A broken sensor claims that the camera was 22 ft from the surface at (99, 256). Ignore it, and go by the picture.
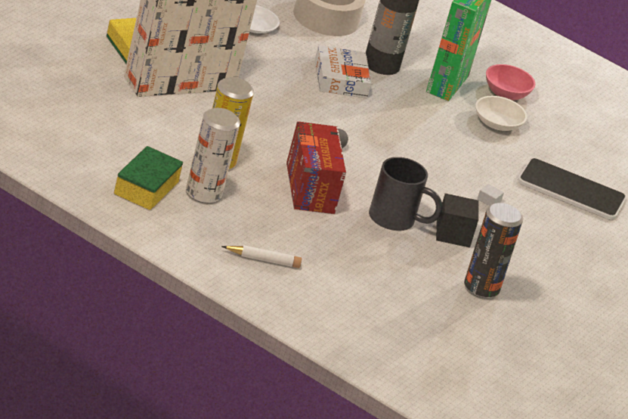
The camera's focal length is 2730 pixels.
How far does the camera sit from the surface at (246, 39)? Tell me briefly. 13.4 ft from the camera.
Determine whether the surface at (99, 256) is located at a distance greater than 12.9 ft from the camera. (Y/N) Y.
